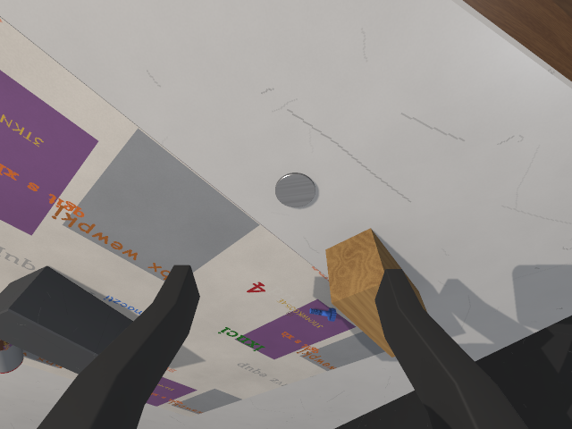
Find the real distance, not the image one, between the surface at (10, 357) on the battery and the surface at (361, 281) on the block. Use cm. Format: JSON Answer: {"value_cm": 31.3}
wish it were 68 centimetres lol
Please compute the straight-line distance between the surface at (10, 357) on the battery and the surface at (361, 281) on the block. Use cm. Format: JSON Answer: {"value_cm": 31.3}
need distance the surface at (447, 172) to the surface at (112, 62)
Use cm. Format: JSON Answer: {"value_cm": 15.8}
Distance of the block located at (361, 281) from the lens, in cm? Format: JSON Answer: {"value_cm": 14.4}
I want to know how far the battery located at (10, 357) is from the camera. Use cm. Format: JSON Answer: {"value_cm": 24.8}
